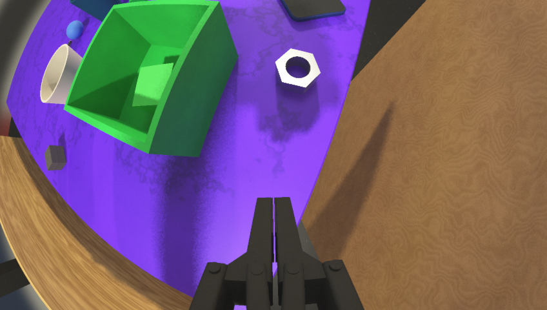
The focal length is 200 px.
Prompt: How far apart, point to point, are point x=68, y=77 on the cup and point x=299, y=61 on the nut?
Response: That's roughly 27.8 centimeters.

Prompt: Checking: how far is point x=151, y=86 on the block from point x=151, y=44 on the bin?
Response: About 10.3 centimeters apart.

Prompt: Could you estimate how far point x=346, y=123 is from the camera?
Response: Its depth is about 74.7 centimeters.

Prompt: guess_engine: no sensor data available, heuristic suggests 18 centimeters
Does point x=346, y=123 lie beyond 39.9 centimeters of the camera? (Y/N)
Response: Y

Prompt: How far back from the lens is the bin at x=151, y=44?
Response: Estimated at 19.3 centimeters.

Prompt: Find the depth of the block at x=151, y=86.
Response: About 14.9 centimeters from the camera.

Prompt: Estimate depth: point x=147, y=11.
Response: I'd estimate 11.9 centimeters.

